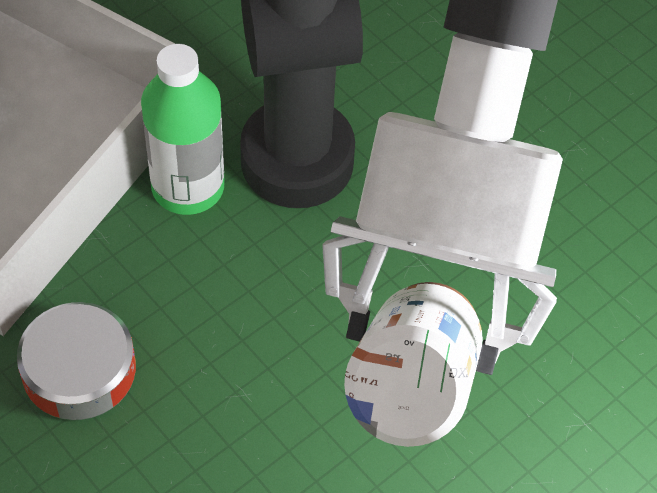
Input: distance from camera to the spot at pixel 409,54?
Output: 129 cm
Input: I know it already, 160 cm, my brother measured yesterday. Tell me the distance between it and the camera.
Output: 160 cm
